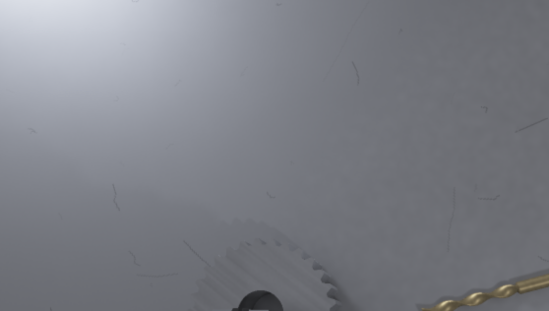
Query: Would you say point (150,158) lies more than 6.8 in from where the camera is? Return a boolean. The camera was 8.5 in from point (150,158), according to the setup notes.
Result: true
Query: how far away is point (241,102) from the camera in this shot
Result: It's 8.4 in away.
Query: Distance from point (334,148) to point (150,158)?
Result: Straight line: 2.5 in.
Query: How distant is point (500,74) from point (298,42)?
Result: Straight line: 2.7 in.
